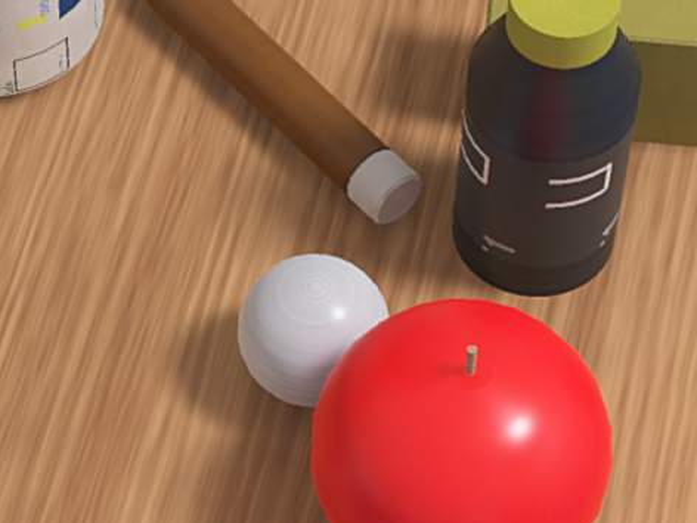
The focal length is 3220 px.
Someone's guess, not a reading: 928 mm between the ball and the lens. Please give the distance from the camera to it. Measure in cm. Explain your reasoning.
Real span ≈ 4.1 cm
Opposite edges: (256, 379), (350, 263)
Span in the image = √((350 − 256)² + (379 − 263)²) = 149 px
Depth = focal length × real span ÷ span in the image = 3220 × 4.1 ÷ 149 = 88.6 cm
